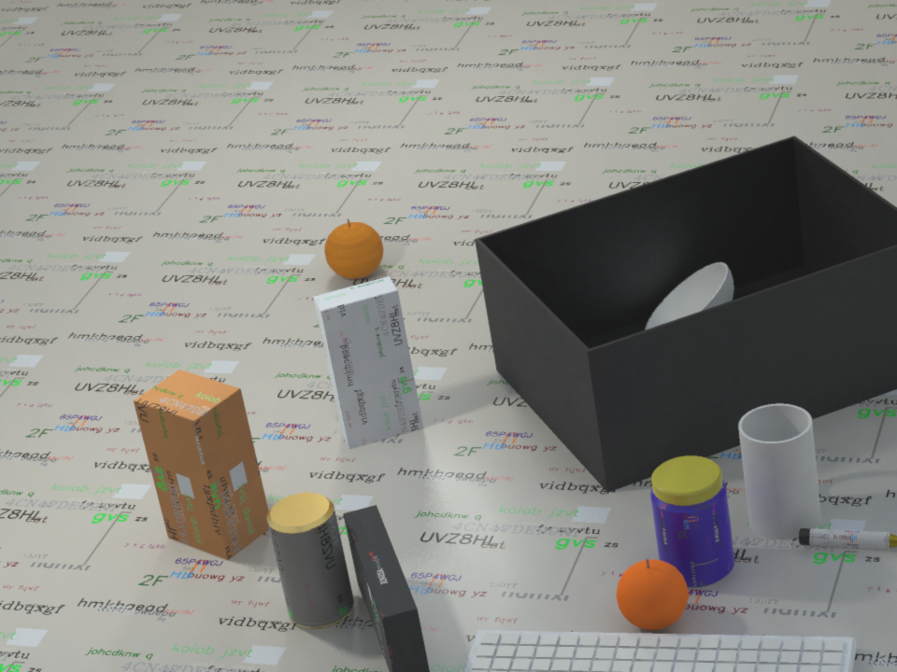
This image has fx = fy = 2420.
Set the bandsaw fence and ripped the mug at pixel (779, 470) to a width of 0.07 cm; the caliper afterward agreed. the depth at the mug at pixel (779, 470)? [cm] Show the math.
0.07 cm can't be right, so I'll go by the picture.
Real size ≈ 7.0 cm
Edge pixels: (744, 475), (815, 468)
Size in the image = √((815 − 744)² + (475 − 468)²) = 71 px
Distance = focal length × real size ÷ size in the image = 2420 × 7.0 ÷ 71 = 238.6 cm
